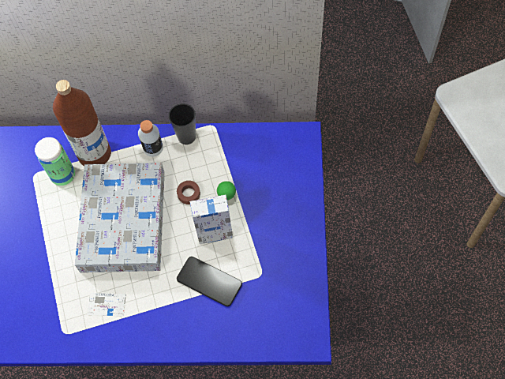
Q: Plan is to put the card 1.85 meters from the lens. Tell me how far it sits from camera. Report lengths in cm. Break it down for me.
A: Physical size ≈ 5.2 cm
Edges: (106, 293), (106, 315)
Apparent size = 315 − 293 = 22 px
Focal length ≈ 740 px
Depth = focal length × physical size ÷ apparent size = 740 × 5.2 ÷ 22 = 174.9 cm
